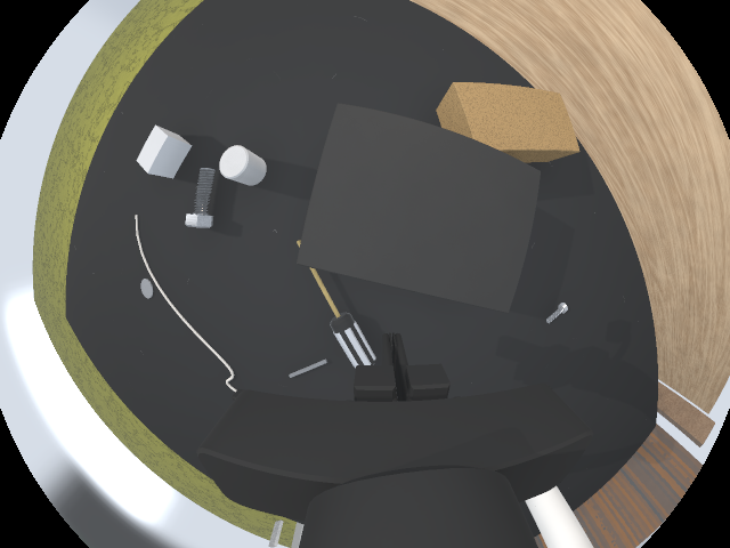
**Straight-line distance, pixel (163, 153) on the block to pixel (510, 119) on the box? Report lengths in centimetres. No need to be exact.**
around 29 cm

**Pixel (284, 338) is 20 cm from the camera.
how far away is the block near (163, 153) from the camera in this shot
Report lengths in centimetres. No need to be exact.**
around 14 cm

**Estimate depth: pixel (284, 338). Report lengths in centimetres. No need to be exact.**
20 cm

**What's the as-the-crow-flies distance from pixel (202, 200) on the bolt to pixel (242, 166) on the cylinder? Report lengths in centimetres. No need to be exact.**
around 6 cm

